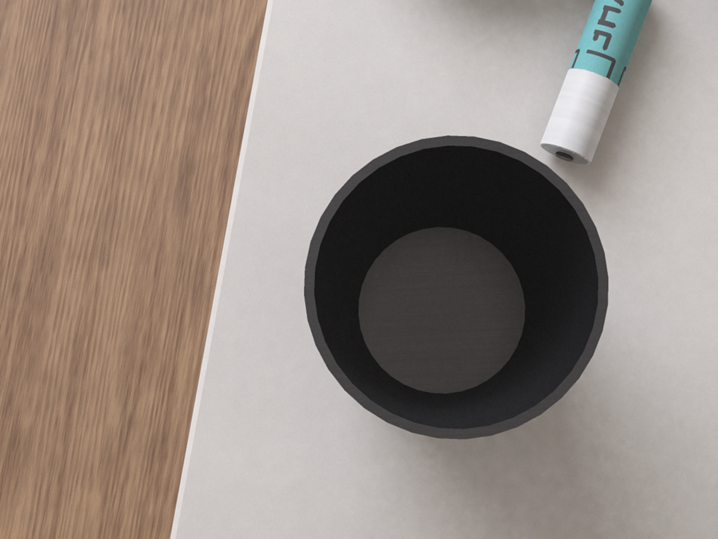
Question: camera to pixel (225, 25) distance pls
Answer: 61.3 inches

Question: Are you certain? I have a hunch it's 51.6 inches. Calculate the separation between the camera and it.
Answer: 61.3 inches

